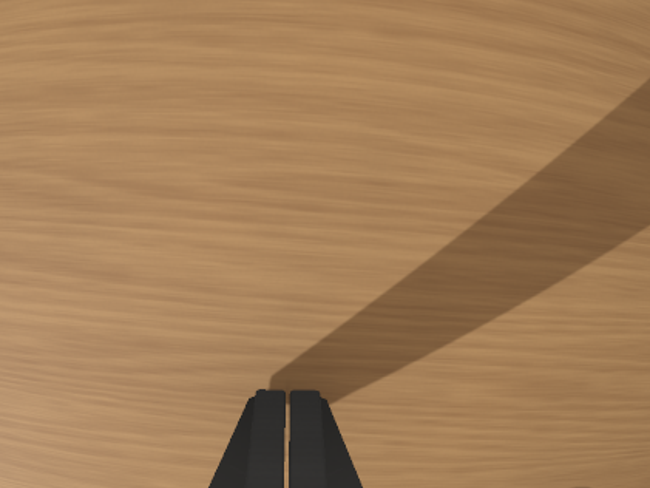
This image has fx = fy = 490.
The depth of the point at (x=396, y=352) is 4.1 inches.
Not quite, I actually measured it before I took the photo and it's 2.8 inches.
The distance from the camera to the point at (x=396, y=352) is 2.8 inches.
